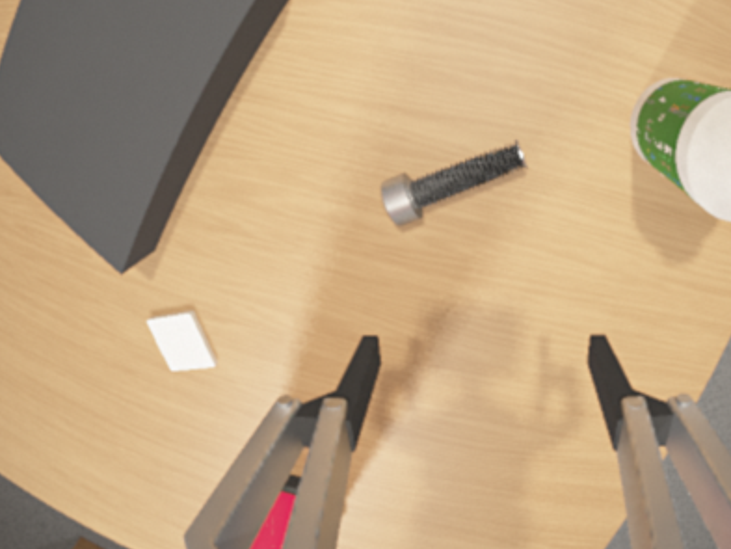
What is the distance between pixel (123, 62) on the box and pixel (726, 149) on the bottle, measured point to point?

About 0.341 meters.

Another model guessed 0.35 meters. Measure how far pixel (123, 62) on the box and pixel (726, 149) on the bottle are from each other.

Estimated: 0.341 meters.

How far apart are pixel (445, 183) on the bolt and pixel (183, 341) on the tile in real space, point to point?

0.267 meters

